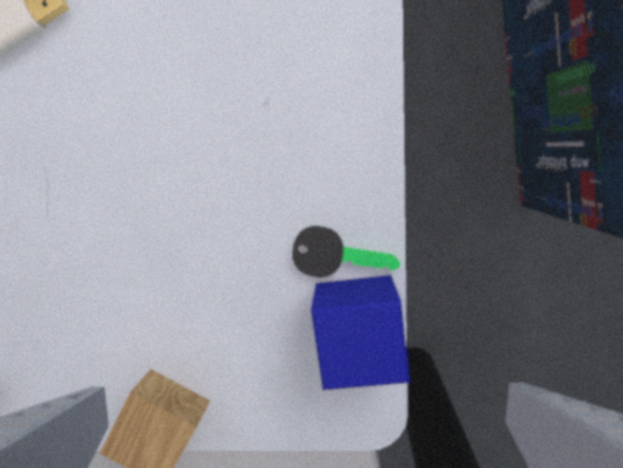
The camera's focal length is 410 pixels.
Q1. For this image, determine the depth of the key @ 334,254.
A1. About 15.9 centimeters.

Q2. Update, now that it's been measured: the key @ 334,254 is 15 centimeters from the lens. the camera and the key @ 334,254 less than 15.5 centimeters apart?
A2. Yes.

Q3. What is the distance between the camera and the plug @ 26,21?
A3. About 13.7 centimeters.

